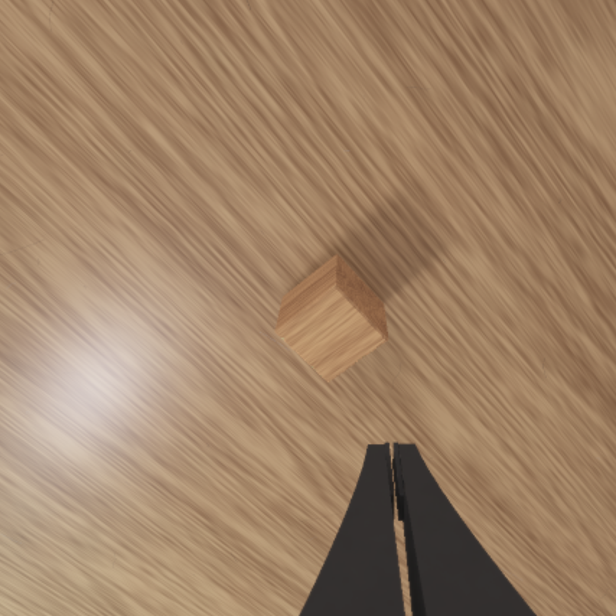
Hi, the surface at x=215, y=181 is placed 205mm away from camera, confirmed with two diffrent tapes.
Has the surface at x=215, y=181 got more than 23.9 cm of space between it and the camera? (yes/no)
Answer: no
